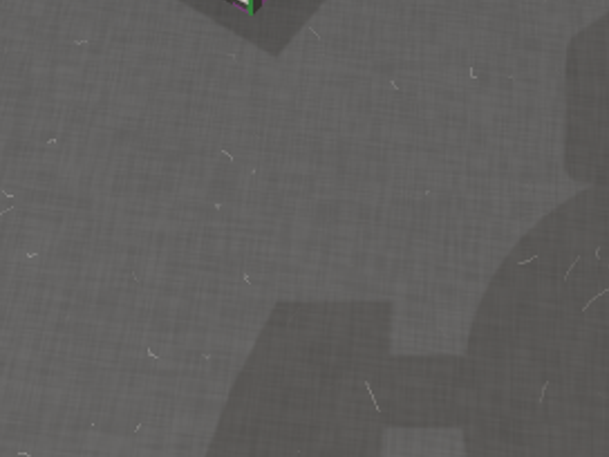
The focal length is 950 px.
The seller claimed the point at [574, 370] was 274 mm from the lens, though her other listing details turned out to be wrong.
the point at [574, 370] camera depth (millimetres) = 253
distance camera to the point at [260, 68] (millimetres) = 292
